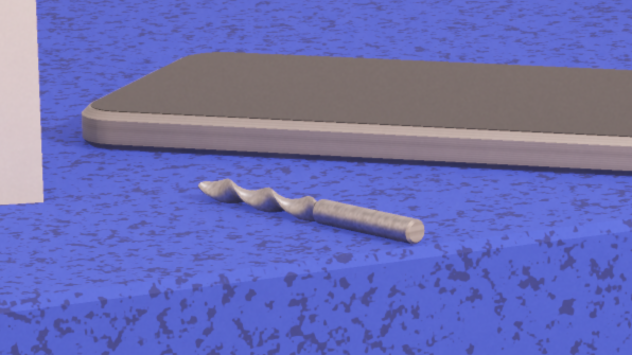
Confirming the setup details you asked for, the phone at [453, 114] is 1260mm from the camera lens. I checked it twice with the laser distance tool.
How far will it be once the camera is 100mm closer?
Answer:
That would be 1160mm.
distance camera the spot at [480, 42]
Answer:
The depth is 1380mm.
